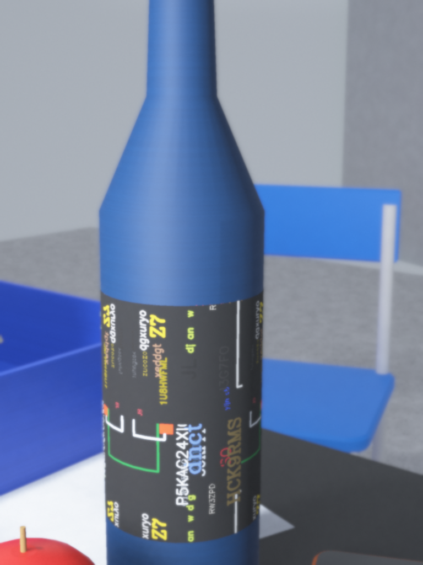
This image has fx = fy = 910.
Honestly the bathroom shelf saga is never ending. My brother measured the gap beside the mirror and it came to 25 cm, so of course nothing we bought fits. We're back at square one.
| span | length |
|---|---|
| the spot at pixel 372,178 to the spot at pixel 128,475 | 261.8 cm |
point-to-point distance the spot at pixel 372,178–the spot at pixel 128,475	261.8 cm
